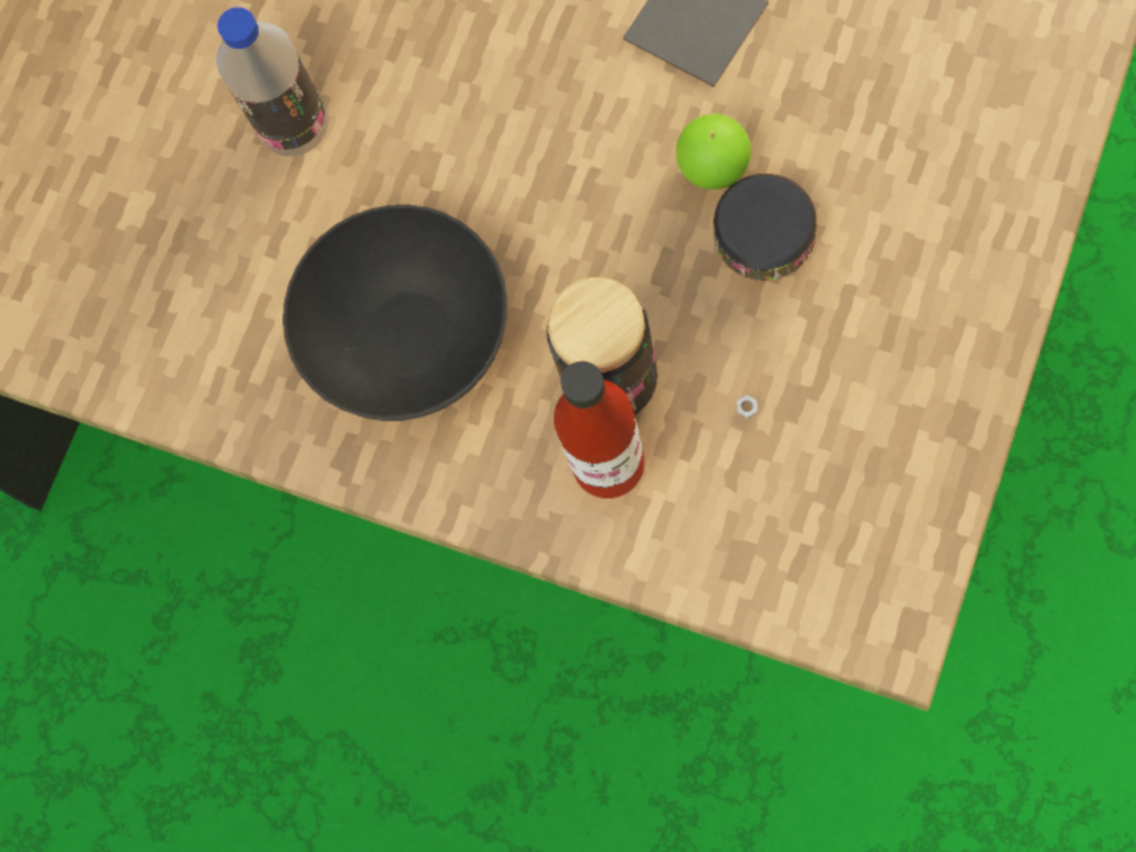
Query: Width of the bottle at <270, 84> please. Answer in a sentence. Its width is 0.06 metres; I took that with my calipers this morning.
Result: It's 0.06 metres, as stated.
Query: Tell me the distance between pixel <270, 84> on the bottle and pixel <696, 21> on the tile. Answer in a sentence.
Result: I get 0.37 metres.
